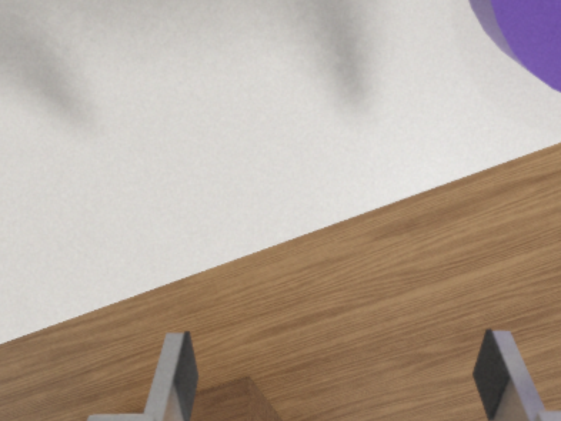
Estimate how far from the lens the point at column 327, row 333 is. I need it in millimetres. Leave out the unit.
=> 1149
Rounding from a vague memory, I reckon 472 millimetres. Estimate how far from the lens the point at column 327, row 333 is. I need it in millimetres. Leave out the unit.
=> 1149
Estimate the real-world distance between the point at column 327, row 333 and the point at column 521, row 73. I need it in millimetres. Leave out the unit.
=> 1035
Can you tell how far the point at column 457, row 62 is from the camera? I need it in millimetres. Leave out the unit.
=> 168
